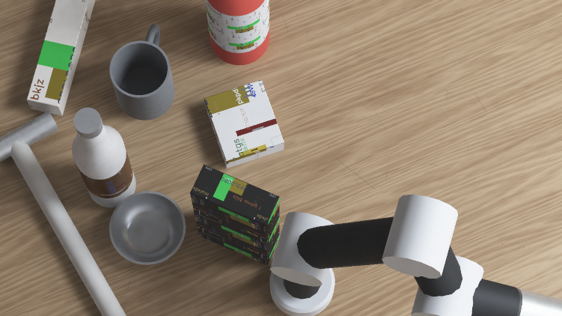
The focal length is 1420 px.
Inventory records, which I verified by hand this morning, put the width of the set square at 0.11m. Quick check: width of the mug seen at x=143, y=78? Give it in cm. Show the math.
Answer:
Distance from the camera: about 176.2 cm
Edge pixels: (112, 83), (169, 66)
Apparent span = sqrt((169 - 112)^2 + (83 - 66)^2) = 59 px
Actual span = distance from the camera * apparent span / focal length = 176.2 * 59 / 1420 = 7.3 cm
